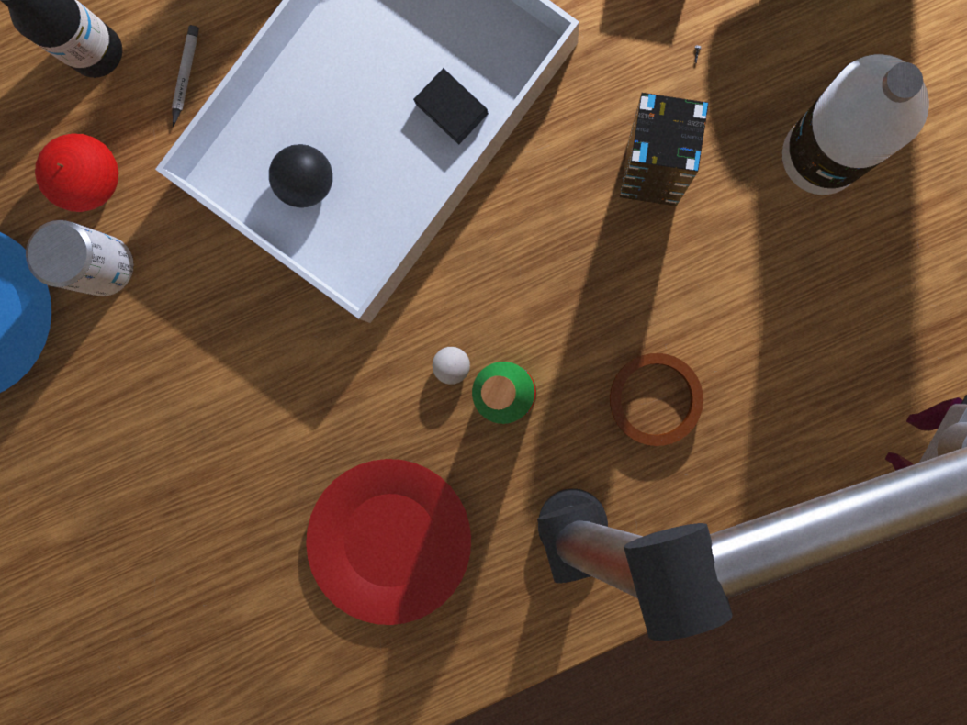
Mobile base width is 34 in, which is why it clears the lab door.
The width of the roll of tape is 3.9 in.
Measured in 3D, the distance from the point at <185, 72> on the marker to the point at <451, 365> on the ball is 17.1 in.
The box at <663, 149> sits 43.1 in from the camera.
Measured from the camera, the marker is 51.1 in away.
